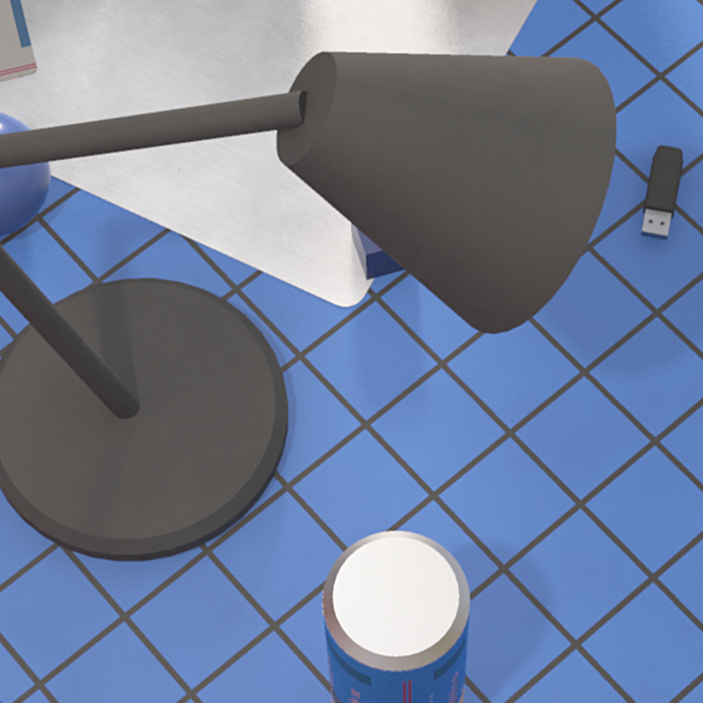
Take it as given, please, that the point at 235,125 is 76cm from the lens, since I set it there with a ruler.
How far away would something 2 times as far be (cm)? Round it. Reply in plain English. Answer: It works out to 152cm.
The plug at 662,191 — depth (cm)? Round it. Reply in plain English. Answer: The depth of the plug at 662,191 is 103cm.
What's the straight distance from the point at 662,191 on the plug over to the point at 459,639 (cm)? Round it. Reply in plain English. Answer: The straight-line distance between the point at 662,191 on the plug and the point at 459,639 is 30cm.
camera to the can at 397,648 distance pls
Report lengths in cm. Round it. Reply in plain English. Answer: In camera coordinates, the can at 397,648 has a depth of 81cm.
